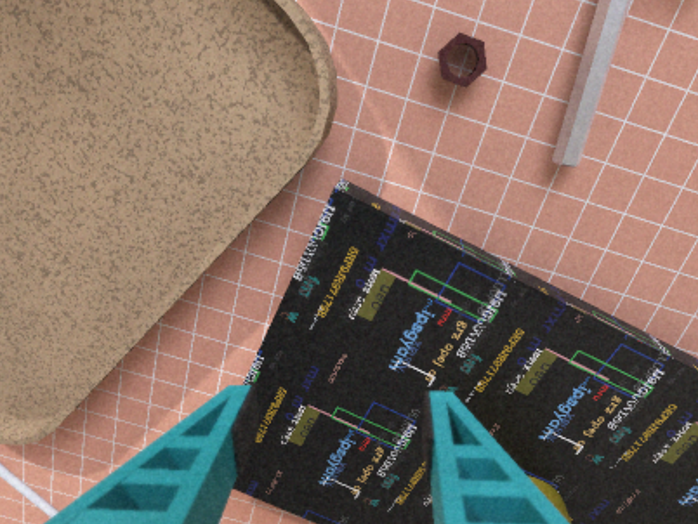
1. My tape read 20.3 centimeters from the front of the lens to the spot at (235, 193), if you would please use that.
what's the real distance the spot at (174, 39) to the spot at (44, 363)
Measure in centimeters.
about 16.7 centimeters
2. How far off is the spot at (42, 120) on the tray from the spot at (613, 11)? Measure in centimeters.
about 21.3 centimeters
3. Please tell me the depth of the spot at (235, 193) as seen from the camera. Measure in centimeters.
20.3 centimeters
